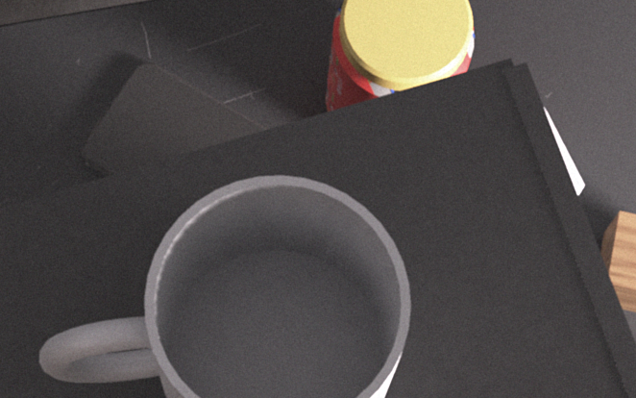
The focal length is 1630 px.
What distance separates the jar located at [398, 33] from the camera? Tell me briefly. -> Estimated at 838mm.
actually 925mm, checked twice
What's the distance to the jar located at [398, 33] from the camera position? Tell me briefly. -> You said it's 925mm.
